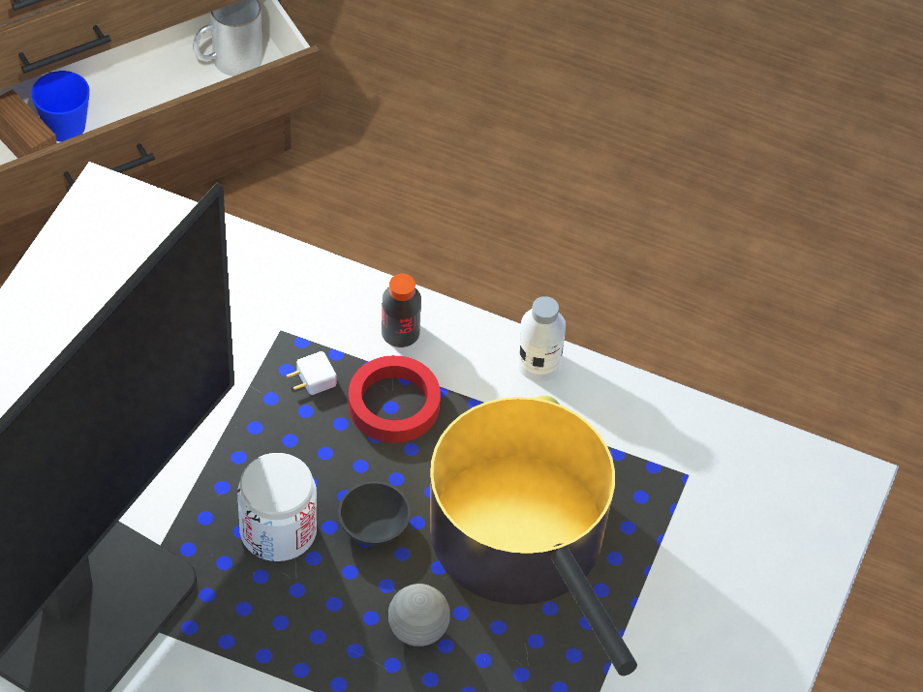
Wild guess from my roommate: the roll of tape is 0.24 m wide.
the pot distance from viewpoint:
2.75 m
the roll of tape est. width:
0.1 m
